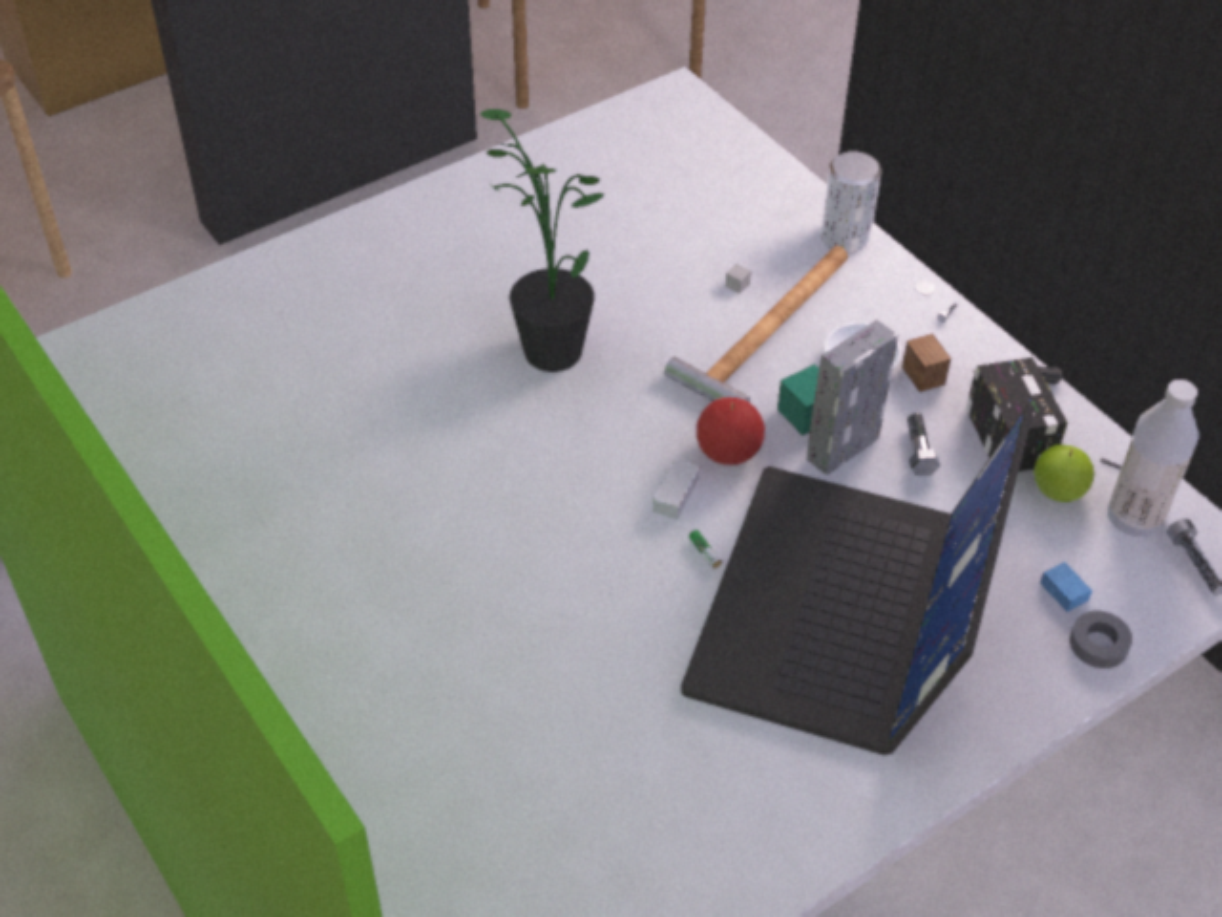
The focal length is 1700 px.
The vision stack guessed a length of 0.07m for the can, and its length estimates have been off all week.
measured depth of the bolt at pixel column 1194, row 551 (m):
1.89
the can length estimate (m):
0.12
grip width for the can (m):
0.06
